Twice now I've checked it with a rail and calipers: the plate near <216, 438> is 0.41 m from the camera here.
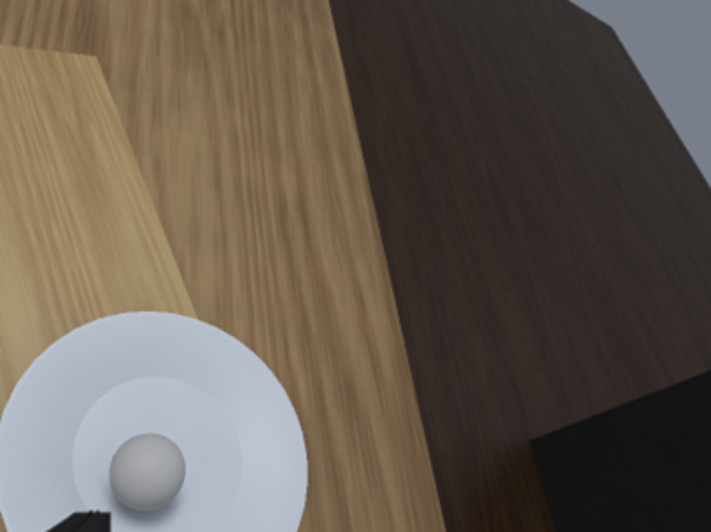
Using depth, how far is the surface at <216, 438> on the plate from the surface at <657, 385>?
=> Straight line: 3.323 m.
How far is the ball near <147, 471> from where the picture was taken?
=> It's 0.323 m away.
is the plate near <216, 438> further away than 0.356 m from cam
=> Yes.
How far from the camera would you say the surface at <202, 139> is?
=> The camera is 0.59 m from the surface at <202, 139>.
